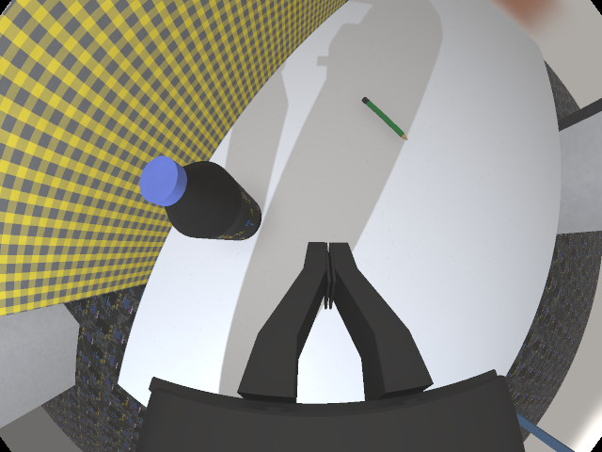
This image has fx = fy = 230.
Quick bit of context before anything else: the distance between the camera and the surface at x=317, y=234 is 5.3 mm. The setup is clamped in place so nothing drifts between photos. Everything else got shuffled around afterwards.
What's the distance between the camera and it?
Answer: That 5.3 mm doesn't fit this picture. I'd estimate 331 mm.
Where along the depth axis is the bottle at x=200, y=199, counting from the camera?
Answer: 152 mm
